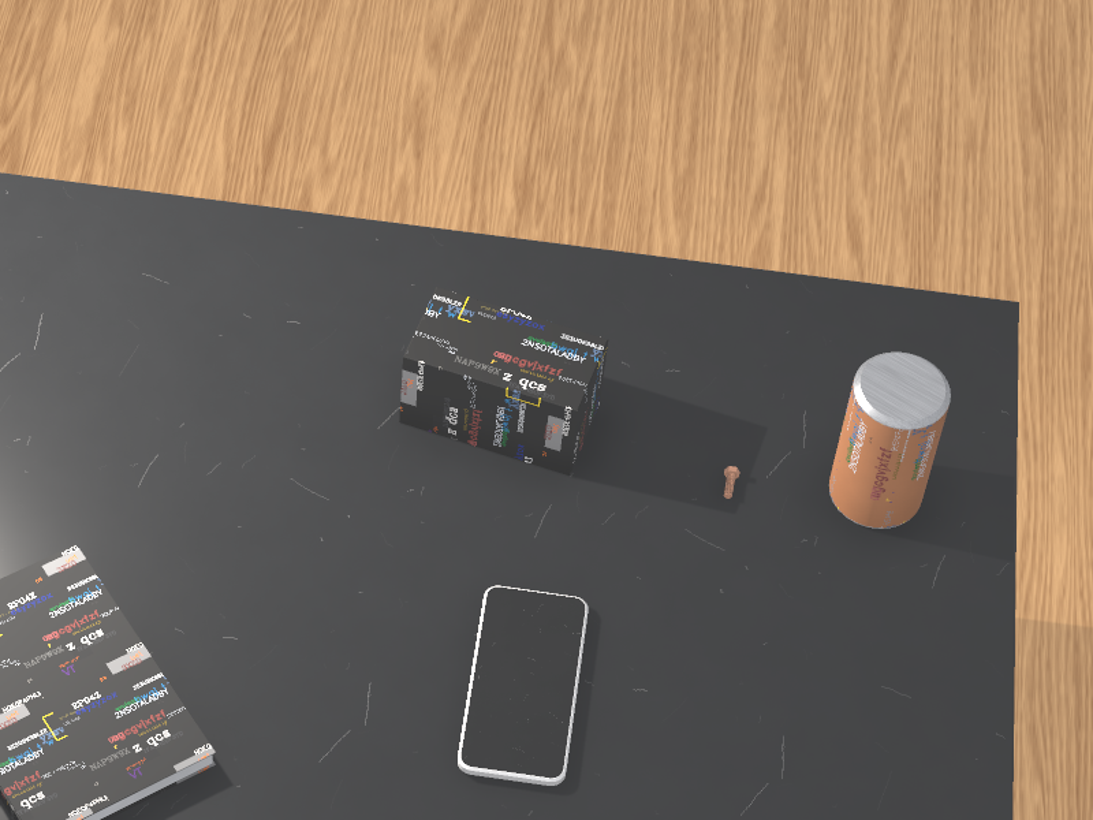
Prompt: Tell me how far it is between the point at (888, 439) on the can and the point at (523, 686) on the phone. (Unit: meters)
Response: 0.3

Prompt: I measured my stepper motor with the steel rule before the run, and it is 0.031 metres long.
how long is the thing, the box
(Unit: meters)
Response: 0.14

